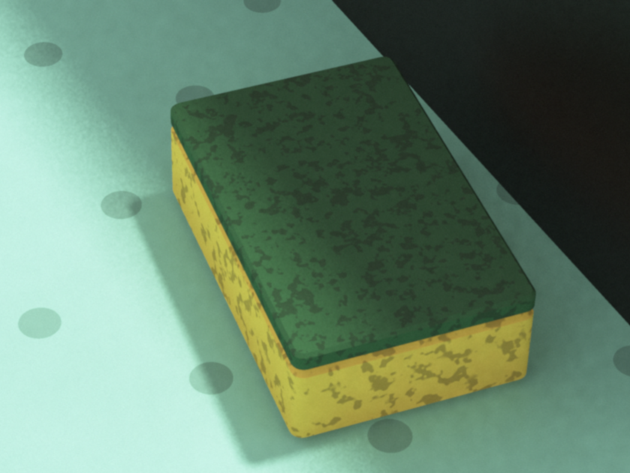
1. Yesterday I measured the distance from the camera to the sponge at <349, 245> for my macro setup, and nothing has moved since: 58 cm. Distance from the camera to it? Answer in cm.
58
